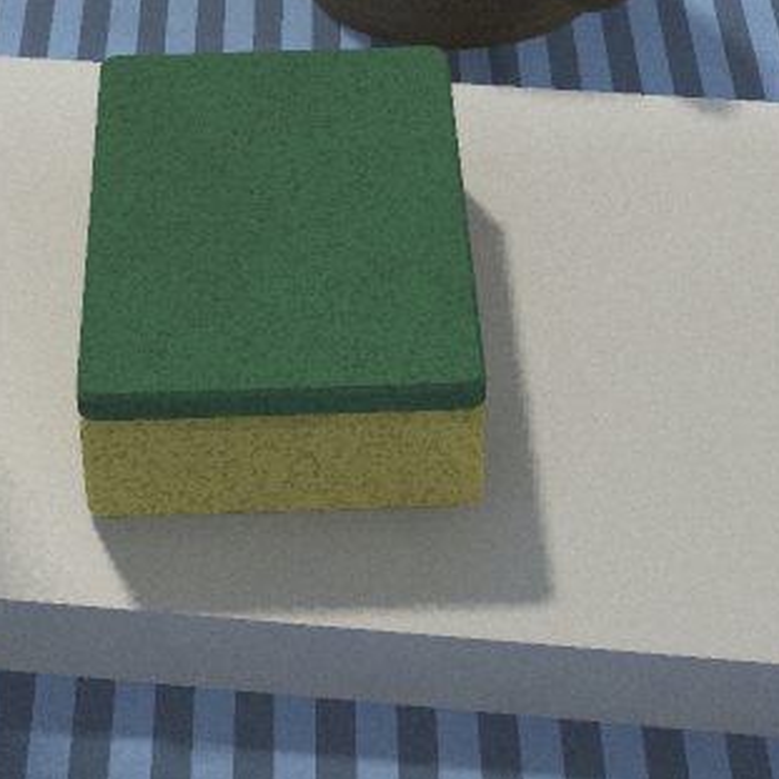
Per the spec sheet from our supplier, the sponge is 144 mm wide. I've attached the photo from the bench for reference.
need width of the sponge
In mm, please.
144
